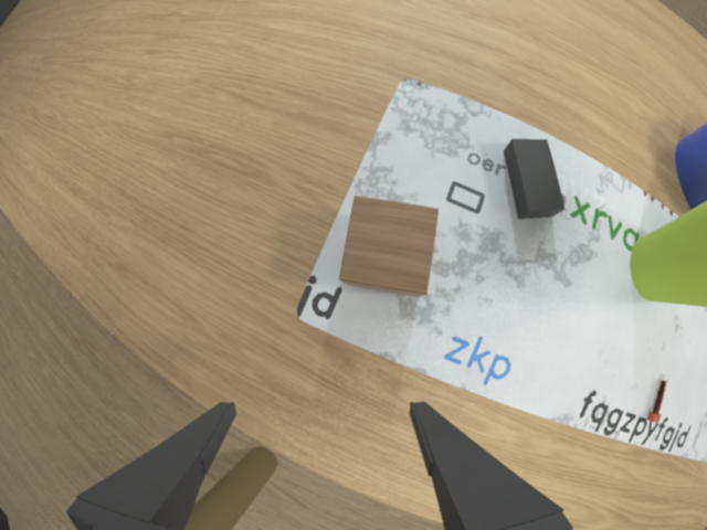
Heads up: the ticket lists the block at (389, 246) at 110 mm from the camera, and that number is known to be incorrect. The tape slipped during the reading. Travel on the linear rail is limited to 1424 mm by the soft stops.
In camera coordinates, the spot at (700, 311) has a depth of 182 mm.
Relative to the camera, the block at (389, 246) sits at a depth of 171 mm.
